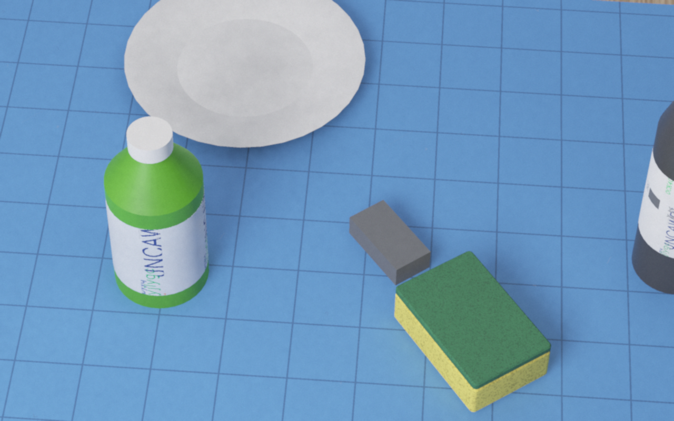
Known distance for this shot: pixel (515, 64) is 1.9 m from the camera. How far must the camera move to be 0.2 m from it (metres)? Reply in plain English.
It works out to 1.7 m.
